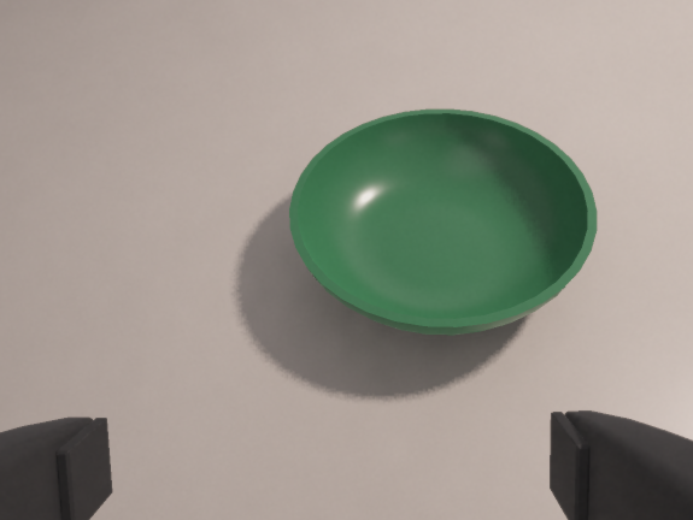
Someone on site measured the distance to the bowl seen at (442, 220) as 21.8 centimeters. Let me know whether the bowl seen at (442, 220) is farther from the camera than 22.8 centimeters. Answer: Nope
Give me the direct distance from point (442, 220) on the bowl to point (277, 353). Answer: Straight line: 7.5 centimeters.
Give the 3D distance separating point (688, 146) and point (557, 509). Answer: Straight line: 15.8 centimeters.
